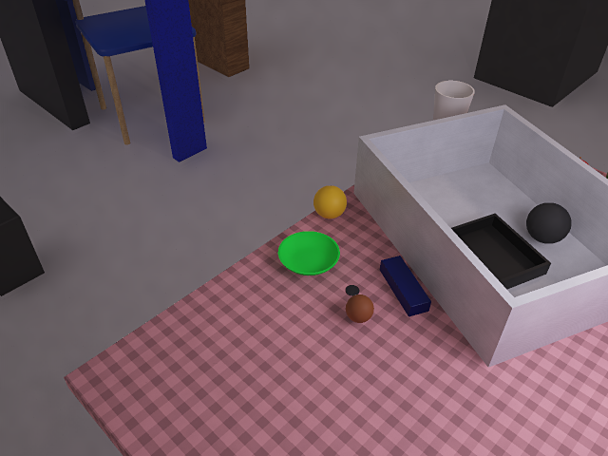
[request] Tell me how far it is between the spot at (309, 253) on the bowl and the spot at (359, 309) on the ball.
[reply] around 159 millimetres
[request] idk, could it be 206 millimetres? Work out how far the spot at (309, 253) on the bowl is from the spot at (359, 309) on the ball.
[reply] around 159 millimetres
